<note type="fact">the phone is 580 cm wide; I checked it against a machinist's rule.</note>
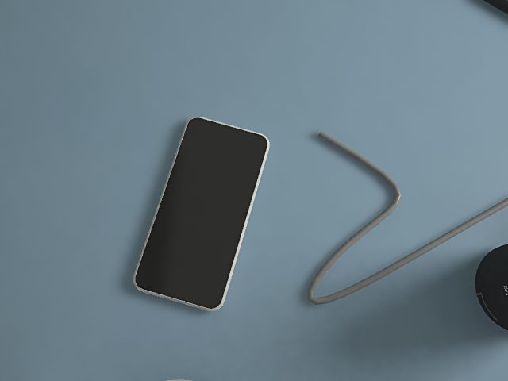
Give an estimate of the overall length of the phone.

15.9 cm

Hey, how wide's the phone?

580 cm can't be right. It looks like about 7.6 cm.

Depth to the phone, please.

44.4 cm

